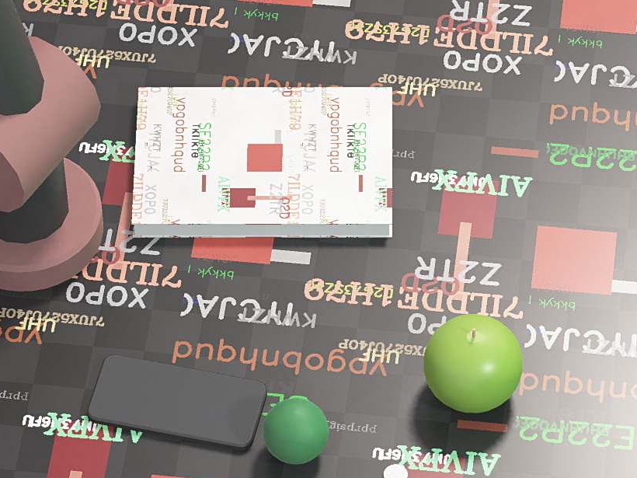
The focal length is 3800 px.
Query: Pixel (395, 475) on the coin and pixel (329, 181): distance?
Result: 0.3 meters
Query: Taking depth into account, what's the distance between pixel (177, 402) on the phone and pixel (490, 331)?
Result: 0.27 meters
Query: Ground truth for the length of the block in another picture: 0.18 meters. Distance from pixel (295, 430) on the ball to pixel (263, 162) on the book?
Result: 0.31 meters
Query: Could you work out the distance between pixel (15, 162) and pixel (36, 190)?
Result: 0.08 meters
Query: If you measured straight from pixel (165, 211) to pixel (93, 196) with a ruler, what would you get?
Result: 0.06 meters
